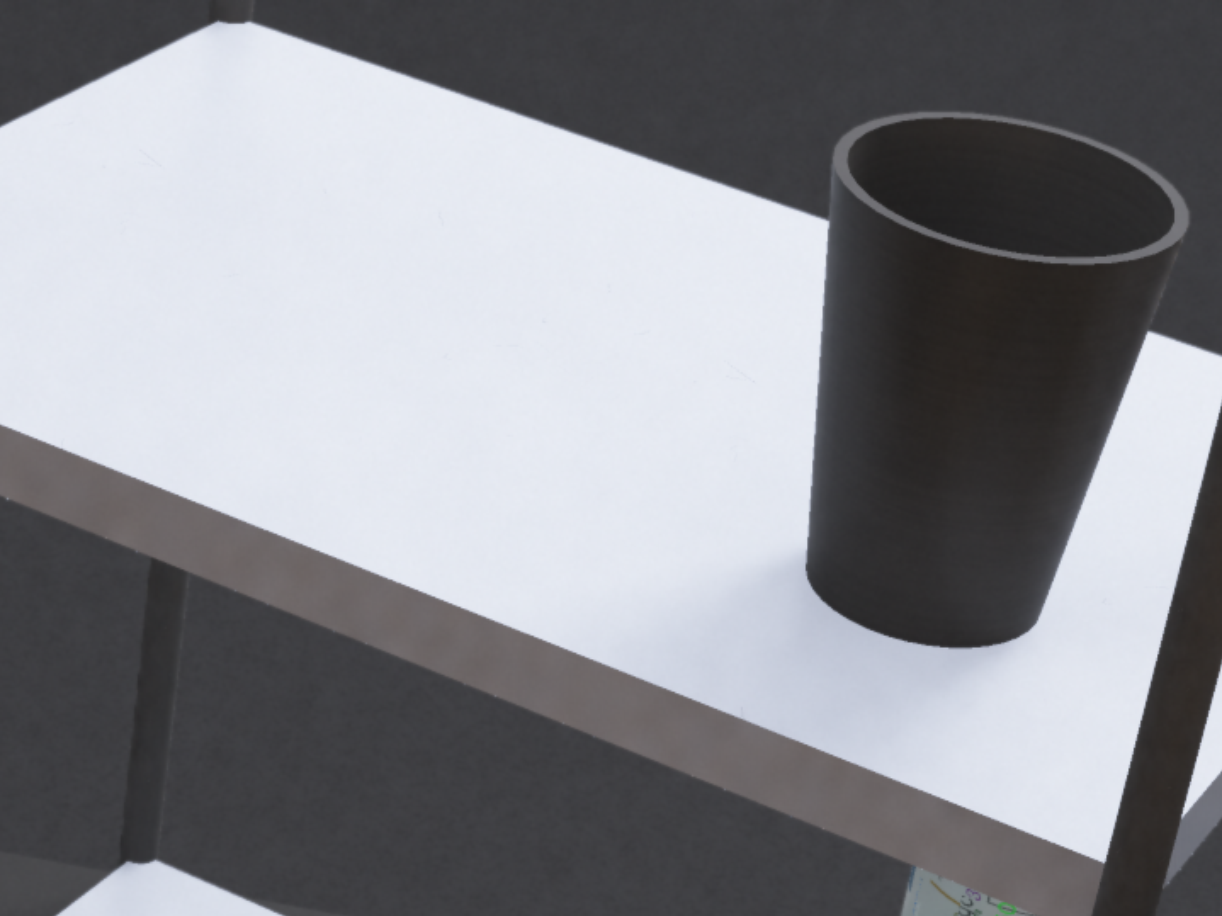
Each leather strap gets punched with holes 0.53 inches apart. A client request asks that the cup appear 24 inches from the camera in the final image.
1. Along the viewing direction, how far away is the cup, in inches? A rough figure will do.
33
